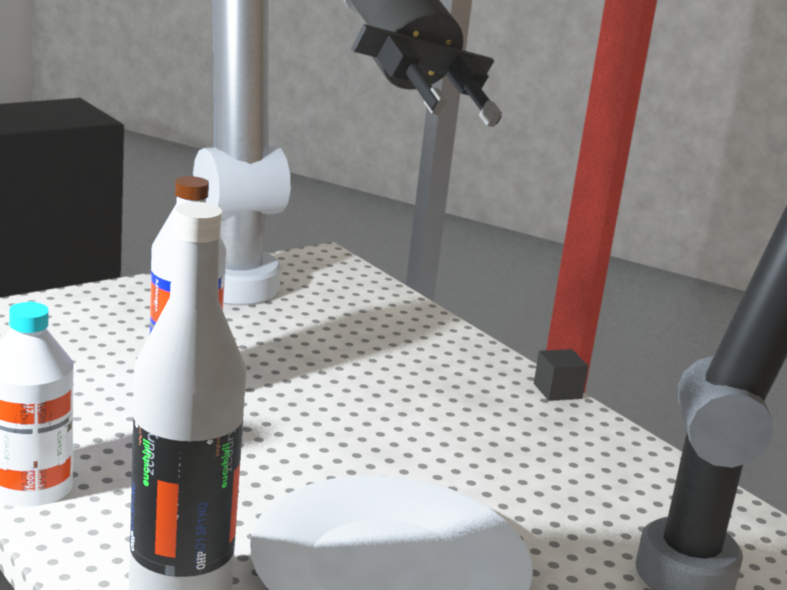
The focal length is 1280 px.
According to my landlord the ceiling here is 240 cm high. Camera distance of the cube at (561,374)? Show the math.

True size ≈ 5.3 cm
Endpoints: (534, 375), (586, 375)
Size in the image = 586 - 534 = 52 px
Distance = focal length × true size / size in the image = 1280 × 5.3 / 52 = 130.5 cm
